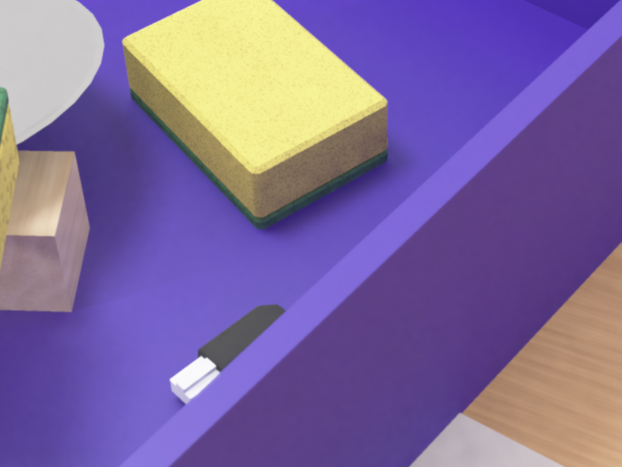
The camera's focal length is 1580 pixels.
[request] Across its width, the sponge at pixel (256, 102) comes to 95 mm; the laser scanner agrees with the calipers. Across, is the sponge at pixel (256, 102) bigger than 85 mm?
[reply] yep
